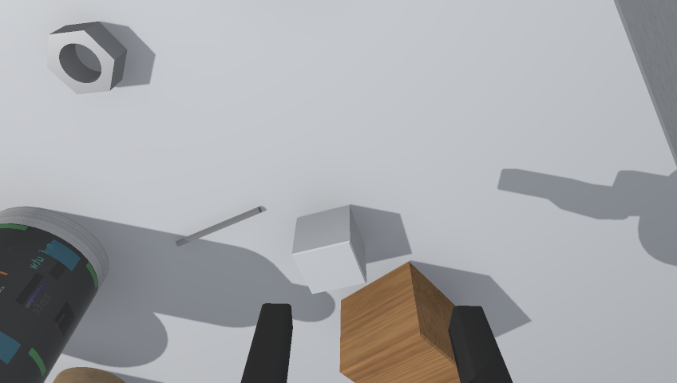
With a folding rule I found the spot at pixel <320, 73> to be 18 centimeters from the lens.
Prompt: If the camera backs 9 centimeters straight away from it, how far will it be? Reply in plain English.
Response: Going by the figure you gave, it's 27 centimeters.

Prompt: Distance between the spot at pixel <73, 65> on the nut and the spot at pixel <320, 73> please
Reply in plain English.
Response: It comes to 9.4 centimeters.

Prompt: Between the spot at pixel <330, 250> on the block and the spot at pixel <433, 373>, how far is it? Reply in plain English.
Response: It comes to 7.9 centimeters.

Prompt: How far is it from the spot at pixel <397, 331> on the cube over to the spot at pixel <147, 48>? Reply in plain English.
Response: 15.9 centimeters

